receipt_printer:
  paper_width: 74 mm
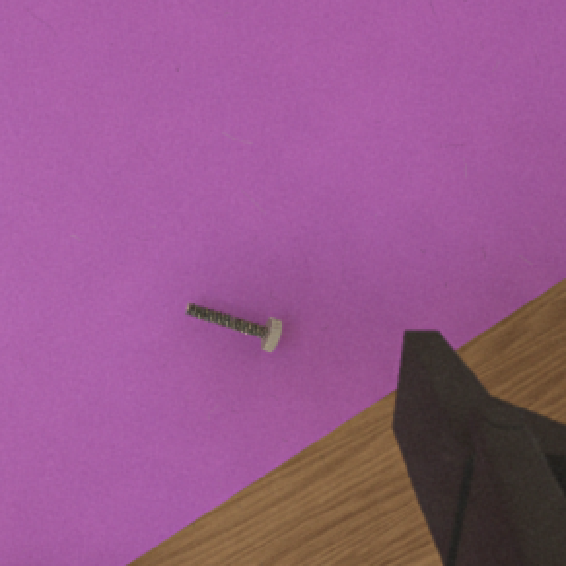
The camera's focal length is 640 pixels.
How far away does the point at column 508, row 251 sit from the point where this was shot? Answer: 255 mm
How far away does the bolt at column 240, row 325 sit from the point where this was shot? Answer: 223 mm
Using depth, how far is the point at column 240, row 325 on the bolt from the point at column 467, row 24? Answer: 144 mm
